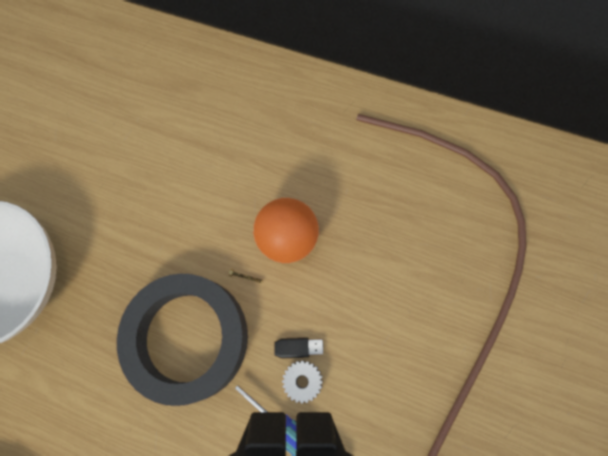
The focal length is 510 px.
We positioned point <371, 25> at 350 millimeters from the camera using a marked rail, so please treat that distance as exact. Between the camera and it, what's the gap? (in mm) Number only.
350
